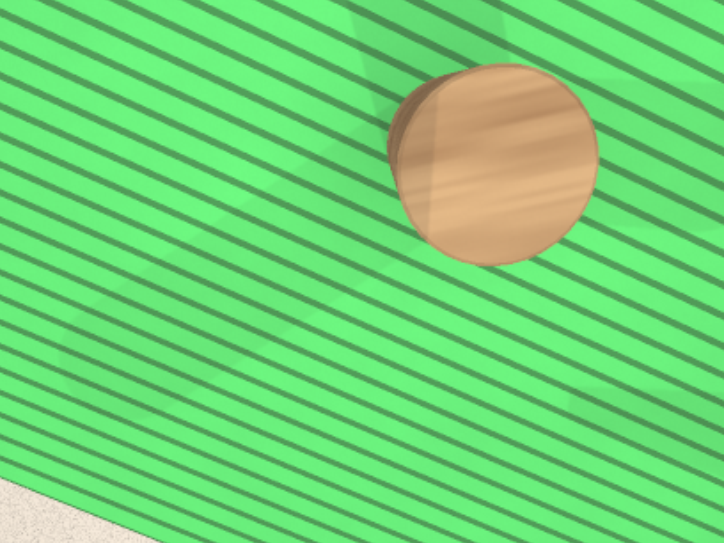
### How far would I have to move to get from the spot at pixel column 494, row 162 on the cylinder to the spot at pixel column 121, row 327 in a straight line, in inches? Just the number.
5.5

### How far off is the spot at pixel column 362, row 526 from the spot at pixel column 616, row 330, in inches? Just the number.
4.3

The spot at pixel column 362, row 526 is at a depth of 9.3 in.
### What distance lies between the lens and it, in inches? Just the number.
9.3

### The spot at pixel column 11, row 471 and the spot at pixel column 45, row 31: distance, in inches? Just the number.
5.9

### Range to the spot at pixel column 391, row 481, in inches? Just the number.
9.1

